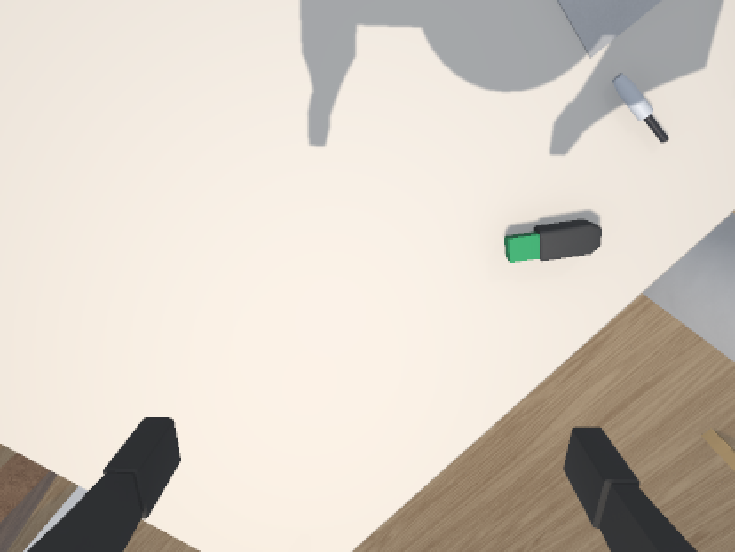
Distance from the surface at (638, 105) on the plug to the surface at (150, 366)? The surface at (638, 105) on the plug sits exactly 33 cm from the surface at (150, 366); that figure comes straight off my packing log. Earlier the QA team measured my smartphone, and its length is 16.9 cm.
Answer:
33 cm
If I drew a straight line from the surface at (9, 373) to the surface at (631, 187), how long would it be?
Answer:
41.7 cm
